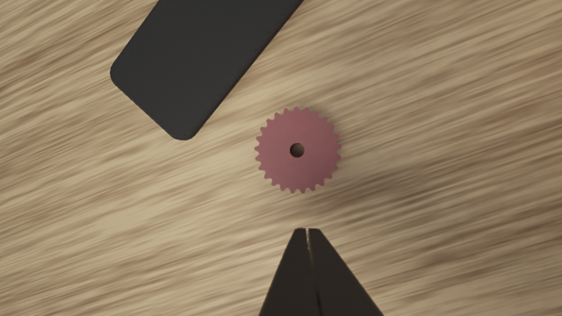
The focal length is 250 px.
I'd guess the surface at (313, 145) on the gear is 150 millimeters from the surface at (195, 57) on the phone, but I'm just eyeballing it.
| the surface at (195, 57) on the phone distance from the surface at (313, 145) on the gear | 96 millimeters |
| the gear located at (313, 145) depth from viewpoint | 145 millimeters |
